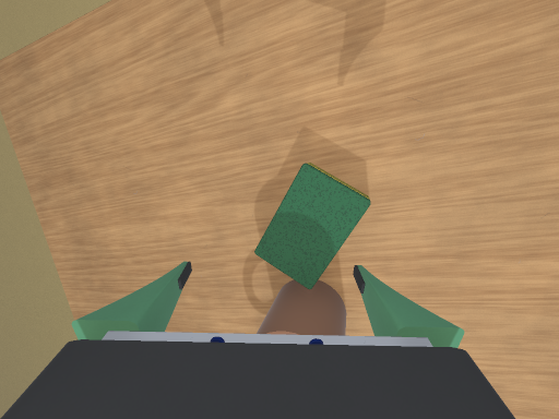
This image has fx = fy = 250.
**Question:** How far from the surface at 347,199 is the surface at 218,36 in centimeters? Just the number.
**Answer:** 18.5

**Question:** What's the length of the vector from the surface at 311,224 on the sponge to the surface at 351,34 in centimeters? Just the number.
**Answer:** 15.3

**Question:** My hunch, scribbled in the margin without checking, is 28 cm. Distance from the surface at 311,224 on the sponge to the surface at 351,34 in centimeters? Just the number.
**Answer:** 15.3

